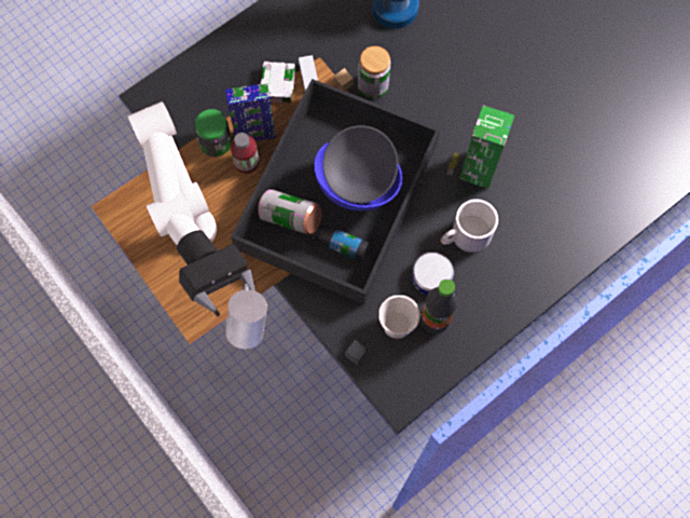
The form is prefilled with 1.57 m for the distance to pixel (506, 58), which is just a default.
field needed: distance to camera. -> About 2.25 m.
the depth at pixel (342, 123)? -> 2.19 m.
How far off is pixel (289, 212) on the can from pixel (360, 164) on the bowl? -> Roughly 0.19 m in a straight line.
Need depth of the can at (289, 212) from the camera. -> The depth is 2.03 m.
